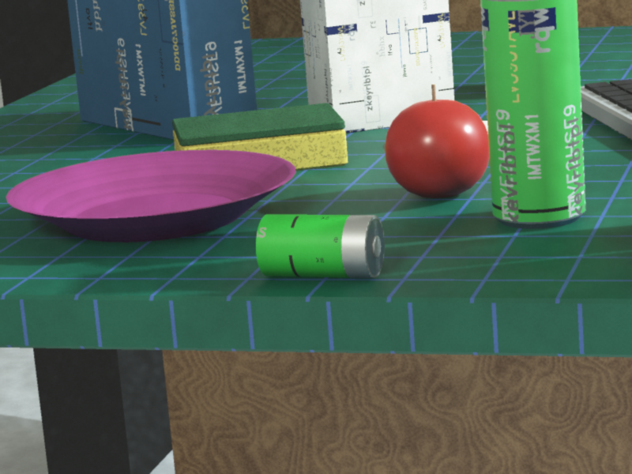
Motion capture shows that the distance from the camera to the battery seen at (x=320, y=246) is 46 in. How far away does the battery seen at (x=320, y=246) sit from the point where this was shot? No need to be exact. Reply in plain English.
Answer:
The distance from the camera to the battery seen at (x=320, y=246) is 46 in.
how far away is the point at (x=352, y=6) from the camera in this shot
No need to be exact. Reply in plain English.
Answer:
The point at (x=352, y=6) is at a depth of 63 in.
